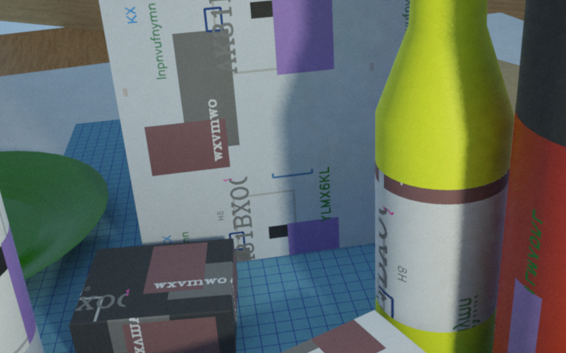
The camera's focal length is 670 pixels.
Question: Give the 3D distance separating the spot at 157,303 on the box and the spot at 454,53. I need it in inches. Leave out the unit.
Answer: 8.1

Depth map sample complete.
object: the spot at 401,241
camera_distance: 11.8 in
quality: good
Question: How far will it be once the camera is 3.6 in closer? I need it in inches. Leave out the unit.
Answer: 8.2

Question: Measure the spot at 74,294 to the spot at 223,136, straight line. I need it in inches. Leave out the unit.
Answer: 5.5

